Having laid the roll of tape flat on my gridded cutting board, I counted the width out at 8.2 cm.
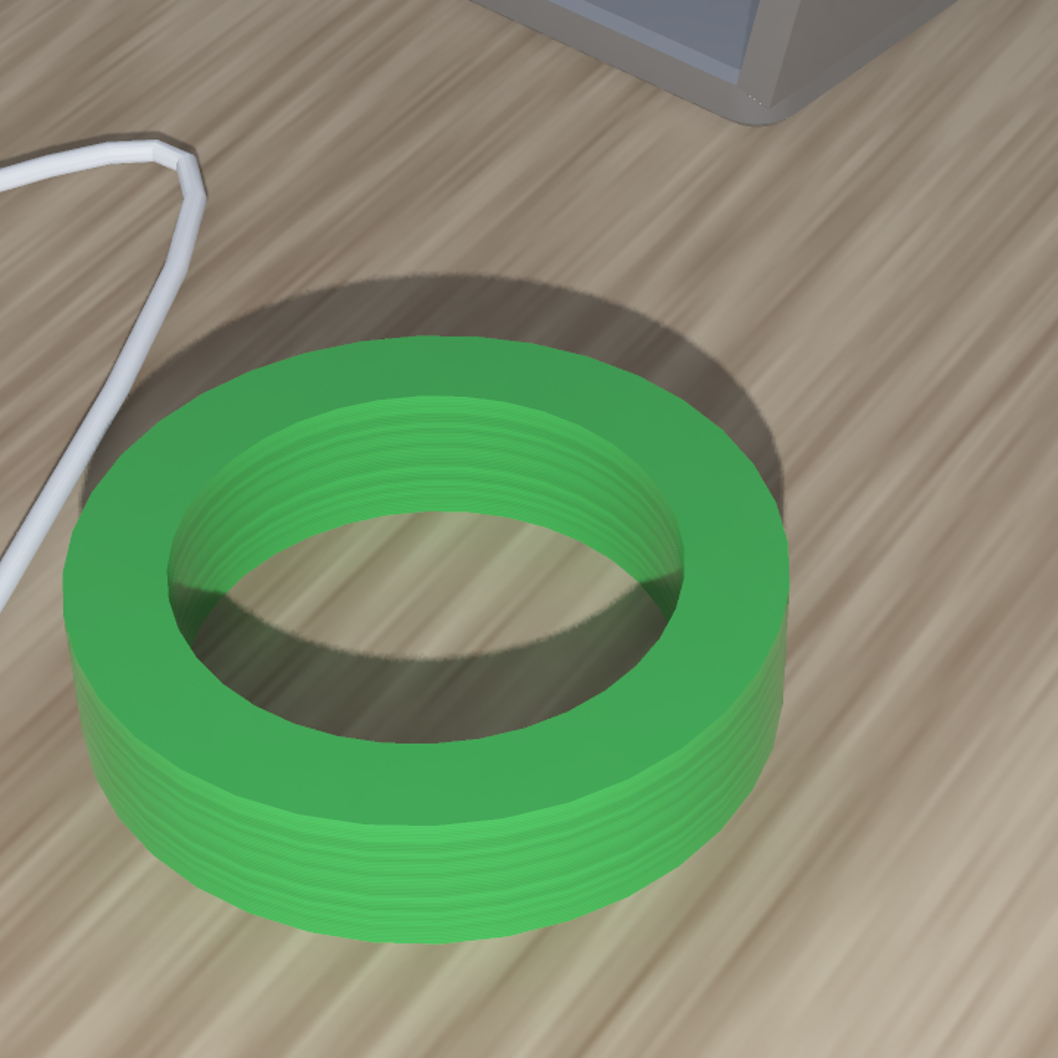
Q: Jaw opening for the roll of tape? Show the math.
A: True size = 8.2 cm (as stated)
So the width is 8.2 cm.
